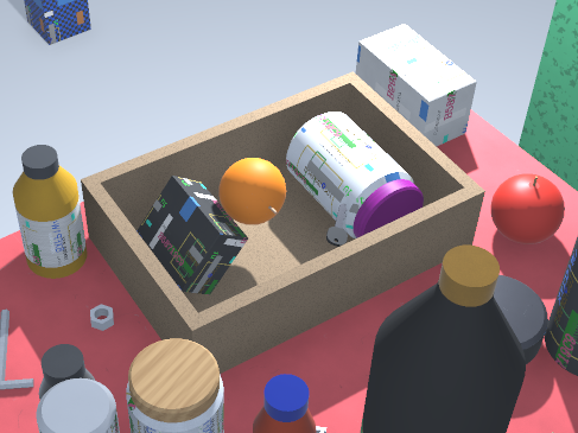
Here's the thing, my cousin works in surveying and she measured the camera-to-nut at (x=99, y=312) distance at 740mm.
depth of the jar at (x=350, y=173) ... 768mm
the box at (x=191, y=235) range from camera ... 736mm
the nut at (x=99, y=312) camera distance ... 740mm
